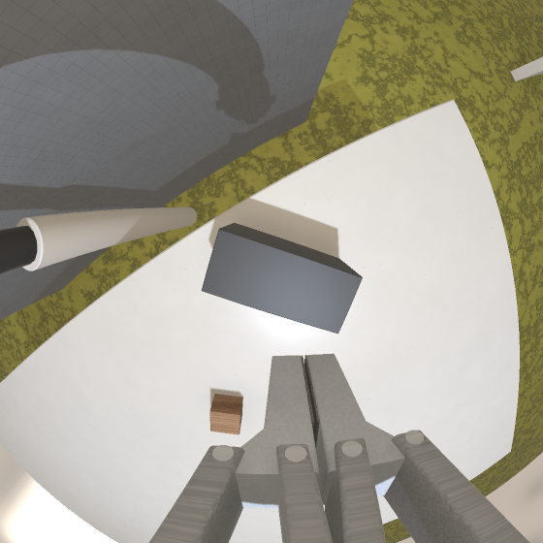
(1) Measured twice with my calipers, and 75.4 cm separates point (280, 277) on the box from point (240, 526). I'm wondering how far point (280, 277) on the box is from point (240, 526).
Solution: 75.4 cm
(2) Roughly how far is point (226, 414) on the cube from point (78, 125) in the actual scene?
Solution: 49.8 cm
